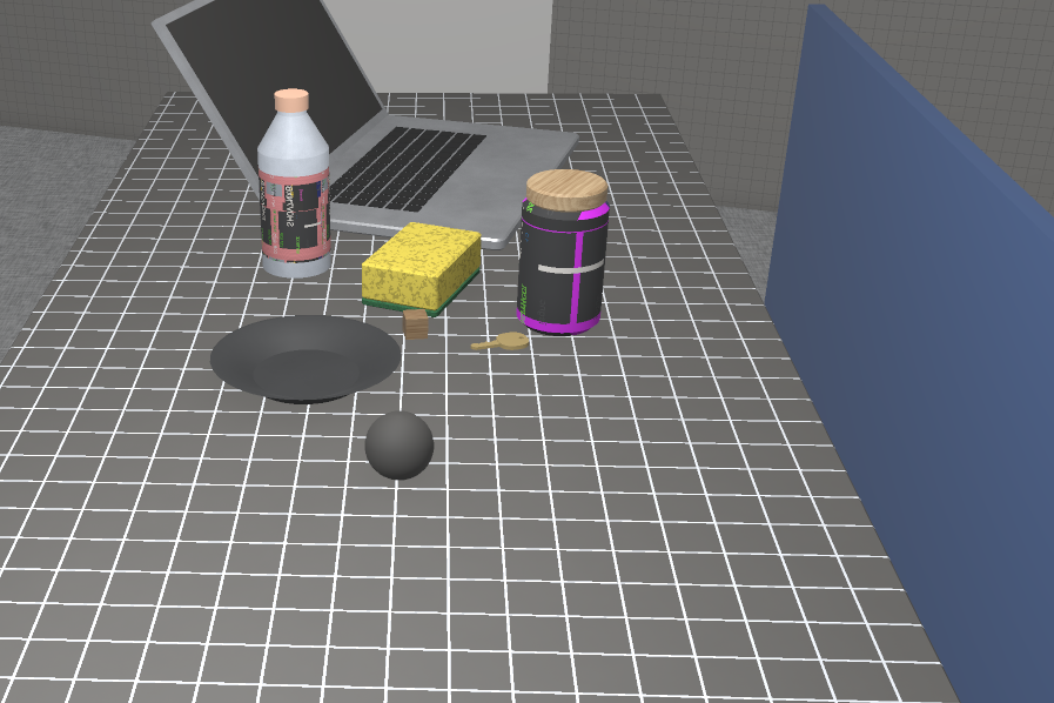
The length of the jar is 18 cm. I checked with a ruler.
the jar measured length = 18 cm
